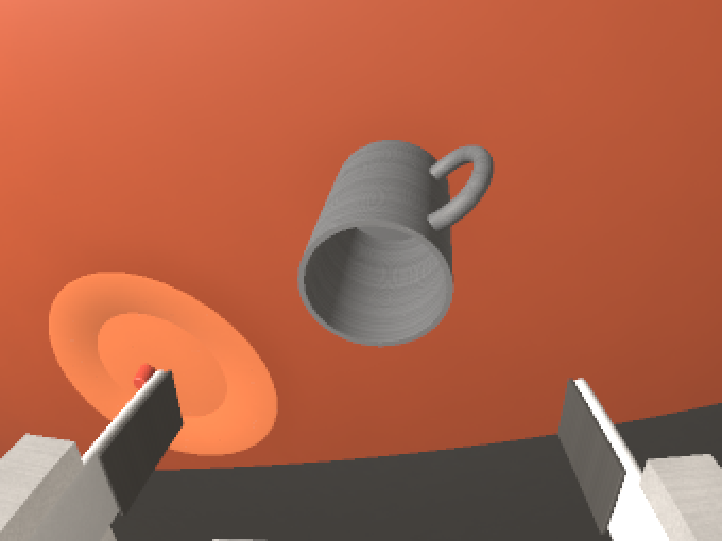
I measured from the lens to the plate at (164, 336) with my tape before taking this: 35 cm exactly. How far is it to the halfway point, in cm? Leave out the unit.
17.5
